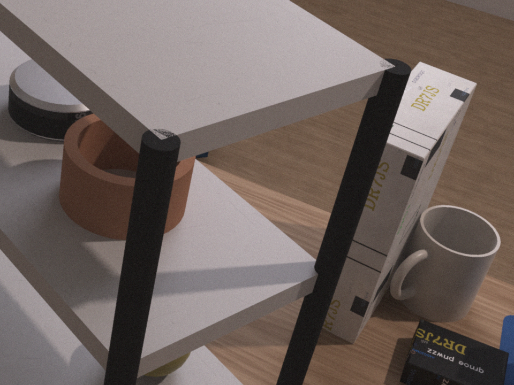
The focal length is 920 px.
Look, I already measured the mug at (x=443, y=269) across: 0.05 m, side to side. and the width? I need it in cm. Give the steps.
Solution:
Actual span = 5.0 cm (given)
No estimate is needed, so the answer is 5.0 cm.
